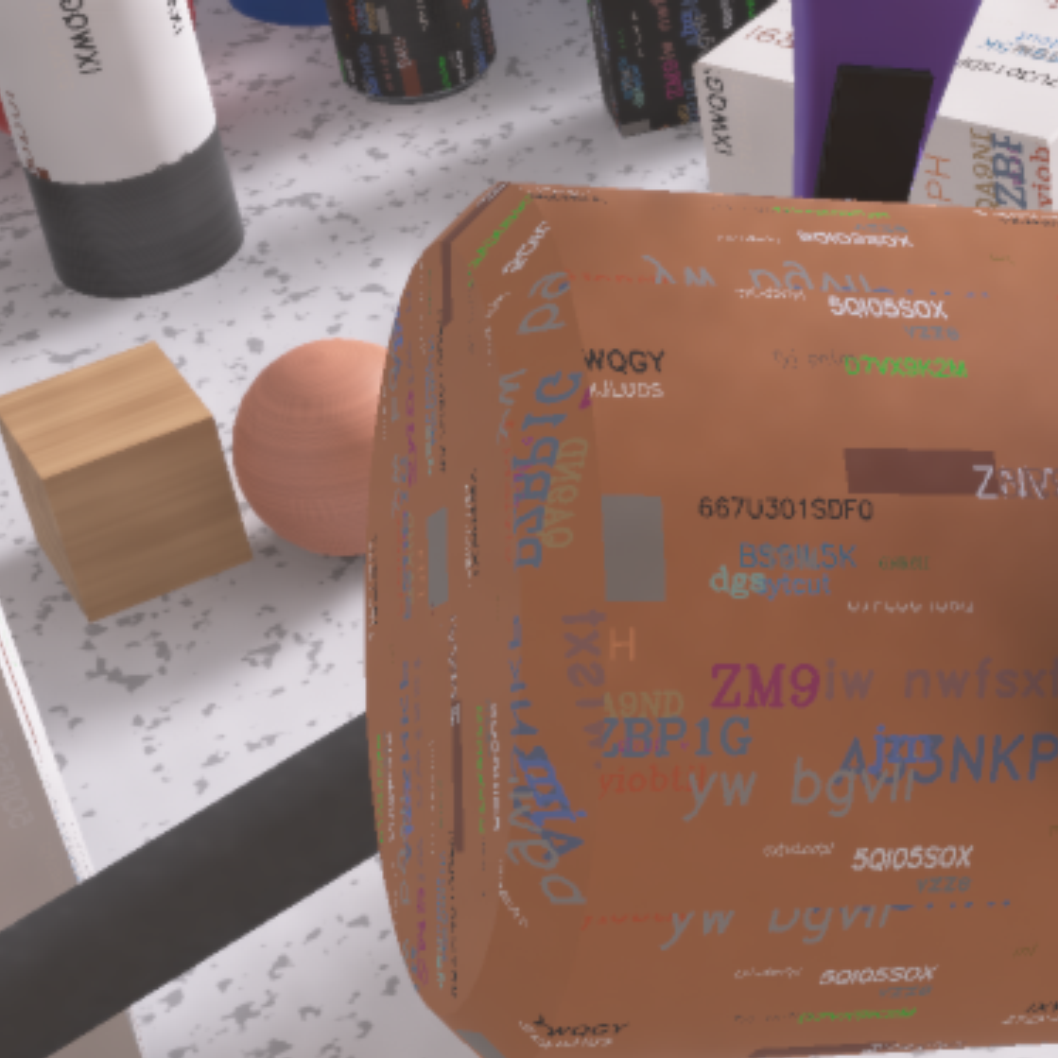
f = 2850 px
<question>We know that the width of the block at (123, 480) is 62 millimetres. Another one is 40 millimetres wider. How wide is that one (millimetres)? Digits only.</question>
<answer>102</answer>
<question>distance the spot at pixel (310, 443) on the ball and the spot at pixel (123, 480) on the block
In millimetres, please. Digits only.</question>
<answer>61</answer>
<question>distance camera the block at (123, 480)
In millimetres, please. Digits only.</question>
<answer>868</answer>
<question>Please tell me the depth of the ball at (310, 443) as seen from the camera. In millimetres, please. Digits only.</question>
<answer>857</answer>
